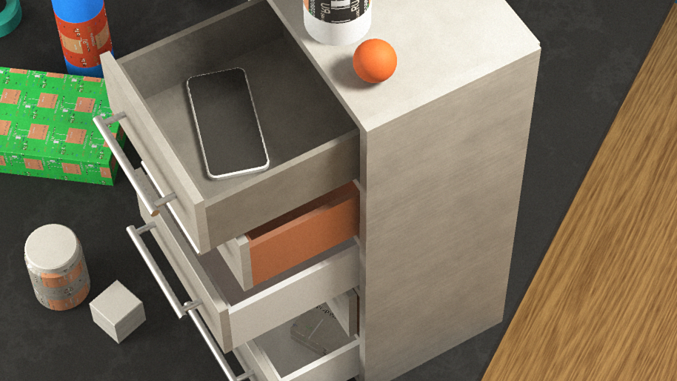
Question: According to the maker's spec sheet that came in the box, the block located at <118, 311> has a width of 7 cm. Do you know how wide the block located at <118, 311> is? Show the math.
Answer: True size = 7.0 cm, as given
So the width is 7.0 cm.
